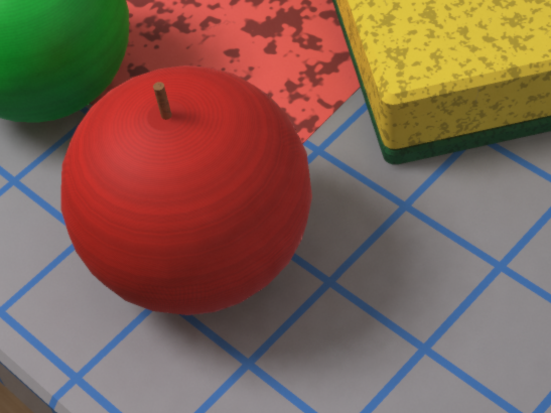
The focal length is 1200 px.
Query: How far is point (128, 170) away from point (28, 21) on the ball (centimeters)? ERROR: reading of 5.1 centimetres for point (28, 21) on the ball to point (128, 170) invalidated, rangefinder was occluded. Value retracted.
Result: ~6.6 centimetres.
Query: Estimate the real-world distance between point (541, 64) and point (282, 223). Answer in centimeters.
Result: ~8.5 centimetres.
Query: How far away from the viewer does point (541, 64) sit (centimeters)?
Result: ~31.3 centimetres.
